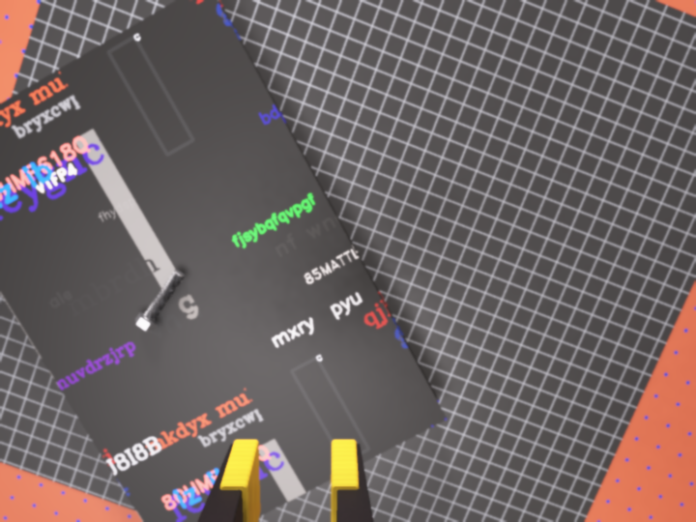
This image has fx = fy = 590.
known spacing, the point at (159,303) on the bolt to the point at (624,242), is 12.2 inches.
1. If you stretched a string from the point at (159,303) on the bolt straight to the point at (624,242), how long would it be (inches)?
12.2
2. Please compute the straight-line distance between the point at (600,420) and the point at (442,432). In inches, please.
4.4
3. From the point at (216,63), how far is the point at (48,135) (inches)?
4.4
